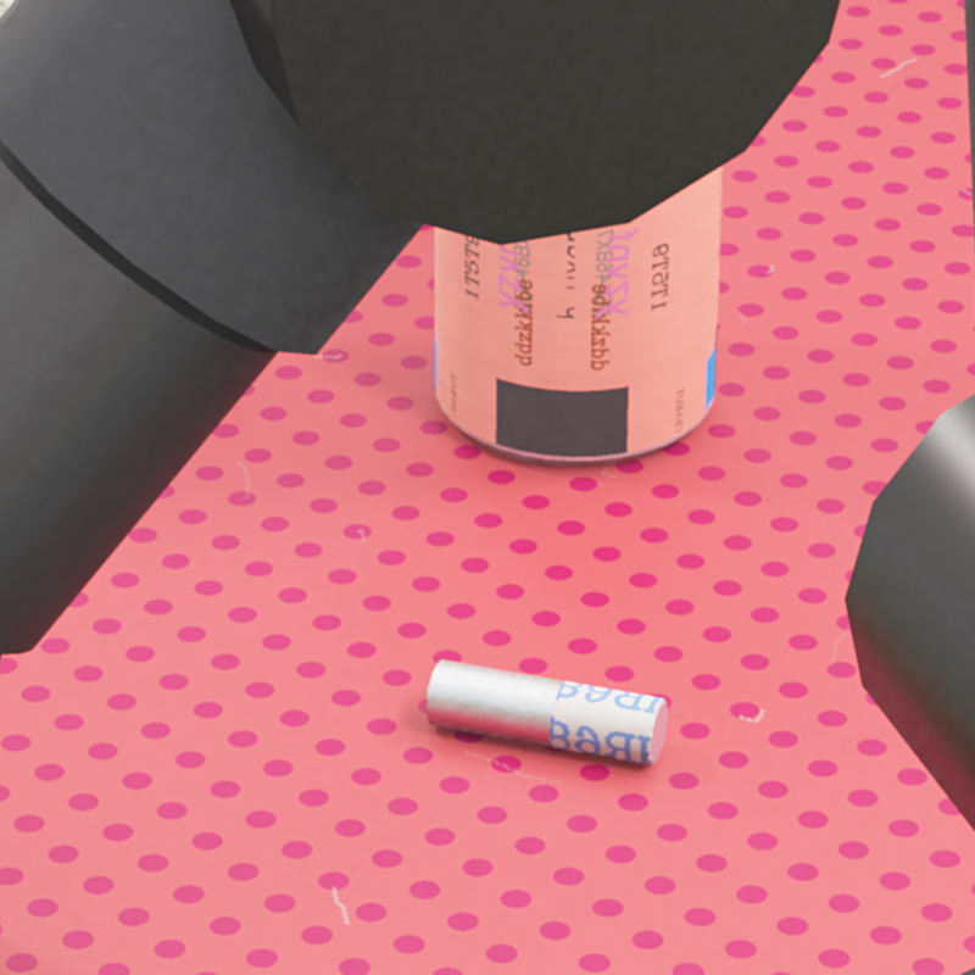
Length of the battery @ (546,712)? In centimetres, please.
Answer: 5.2 cm
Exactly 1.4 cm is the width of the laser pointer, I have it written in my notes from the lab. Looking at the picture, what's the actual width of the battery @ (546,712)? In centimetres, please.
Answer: 1.4 cm
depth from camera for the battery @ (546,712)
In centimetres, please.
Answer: 119.3 cm
